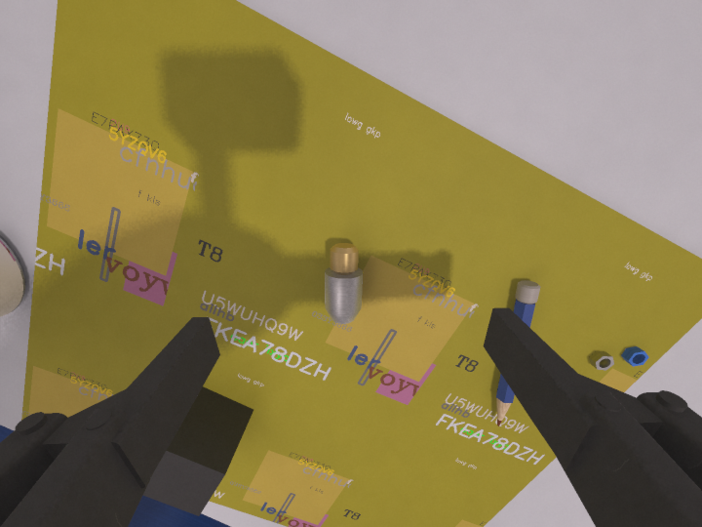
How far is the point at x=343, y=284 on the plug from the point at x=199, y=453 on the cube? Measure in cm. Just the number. 12.3
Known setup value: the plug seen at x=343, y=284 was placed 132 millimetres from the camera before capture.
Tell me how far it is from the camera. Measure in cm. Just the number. 13.2
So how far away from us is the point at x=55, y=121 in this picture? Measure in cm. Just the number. 13
